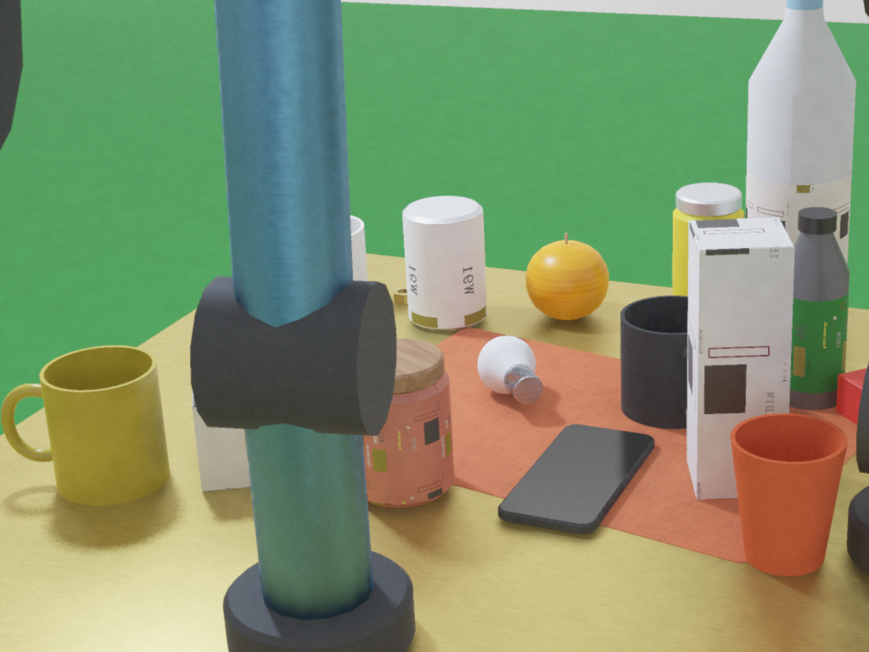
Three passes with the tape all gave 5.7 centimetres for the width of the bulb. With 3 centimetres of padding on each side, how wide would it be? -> 11.7 centimetres
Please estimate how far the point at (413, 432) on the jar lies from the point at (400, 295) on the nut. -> 51.6 centimetres
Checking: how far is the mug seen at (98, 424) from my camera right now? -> 148 centimetres
